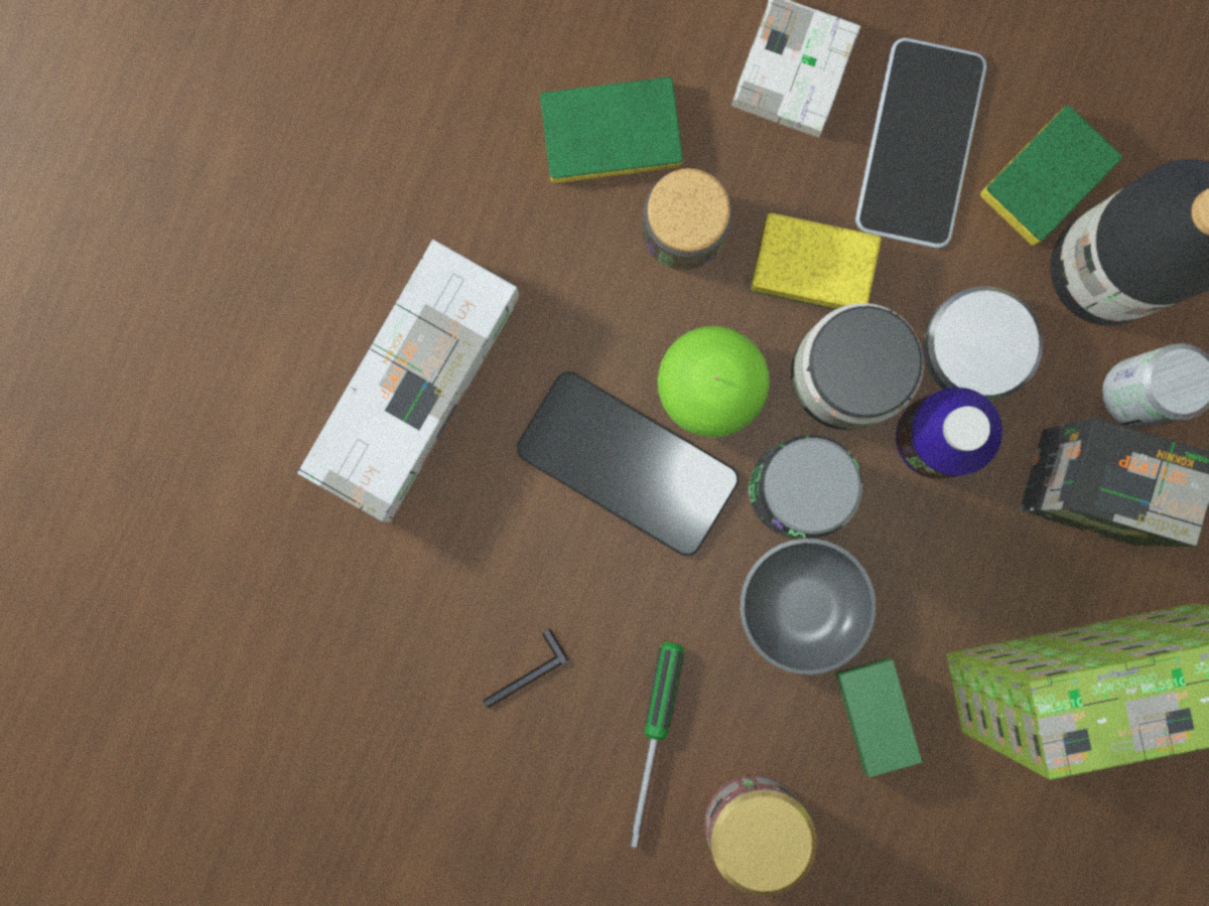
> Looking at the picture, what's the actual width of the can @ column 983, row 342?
I'd say 0.09 m.
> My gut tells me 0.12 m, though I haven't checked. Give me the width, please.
Probably around 0.09 m.
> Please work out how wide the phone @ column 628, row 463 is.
Around 0.08 m, I'd say.
